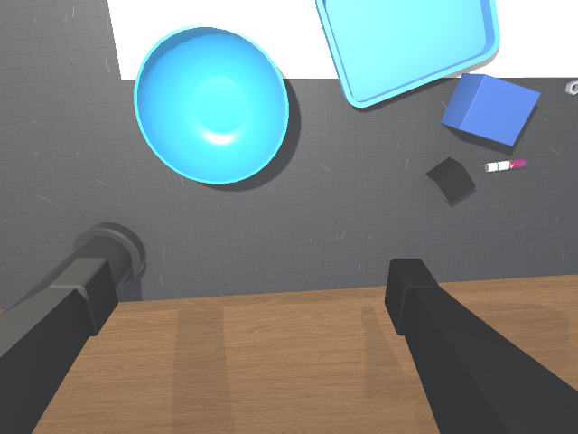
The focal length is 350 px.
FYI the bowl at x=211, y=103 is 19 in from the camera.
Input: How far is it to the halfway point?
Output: 9.5 in.
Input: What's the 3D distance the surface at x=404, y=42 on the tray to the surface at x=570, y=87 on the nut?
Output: Around 9.2 in.
